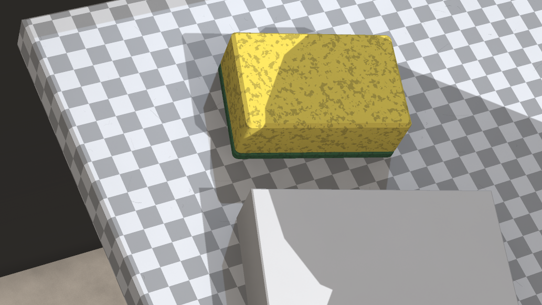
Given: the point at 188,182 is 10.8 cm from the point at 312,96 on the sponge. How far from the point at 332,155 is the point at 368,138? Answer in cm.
3.1 cm
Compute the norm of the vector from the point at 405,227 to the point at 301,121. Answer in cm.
10.5 cm
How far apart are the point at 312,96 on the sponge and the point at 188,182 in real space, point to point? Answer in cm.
10.8 cm
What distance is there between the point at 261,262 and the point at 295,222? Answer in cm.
4 cm
